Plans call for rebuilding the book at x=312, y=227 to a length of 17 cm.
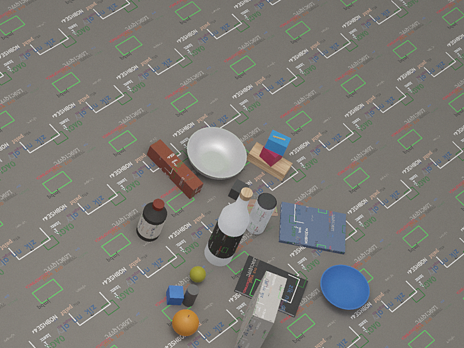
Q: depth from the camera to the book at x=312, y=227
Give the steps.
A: Real size ≈ 18.3 cm
Edge pixels: (280, 221), (344, 234)
Size in the image = √((344 - 280)² + (234 - 221)²) = 65 px
Focal length ≈ 1630 px
Depth = focal length × real size / size in the image = 1630 × 18.3 / 65 = 458.9 cm
